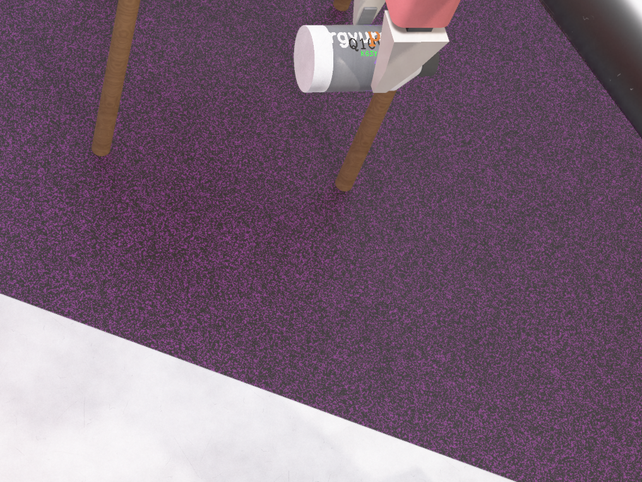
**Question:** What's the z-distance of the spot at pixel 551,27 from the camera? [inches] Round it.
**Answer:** 97 inches

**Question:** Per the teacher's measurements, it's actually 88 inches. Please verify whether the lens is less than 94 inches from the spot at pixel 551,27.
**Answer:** Yep

